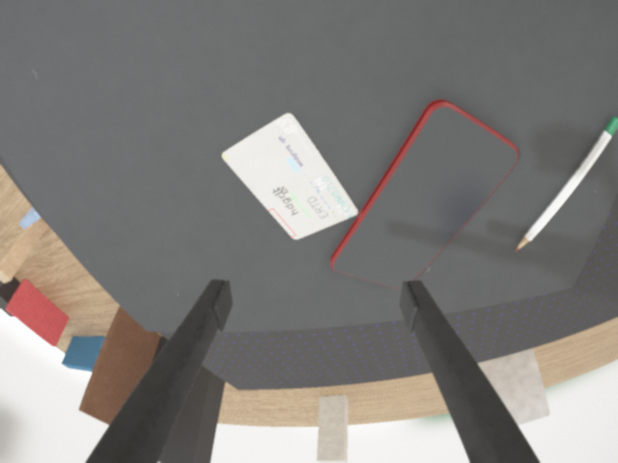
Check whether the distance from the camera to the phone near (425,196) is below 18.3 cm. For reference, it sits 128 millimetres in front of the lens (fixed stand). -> Yes.
